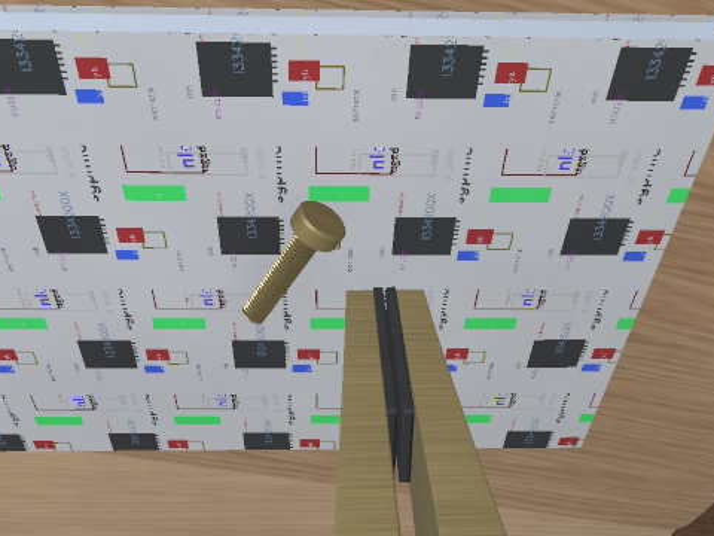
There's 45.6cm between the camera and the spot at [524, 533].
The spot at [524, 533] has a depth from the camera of 45.6cm.
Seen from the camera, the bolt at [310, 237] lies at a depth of 23.3cm.
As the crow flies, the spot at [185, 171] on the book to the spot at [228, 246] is 3.5cm.
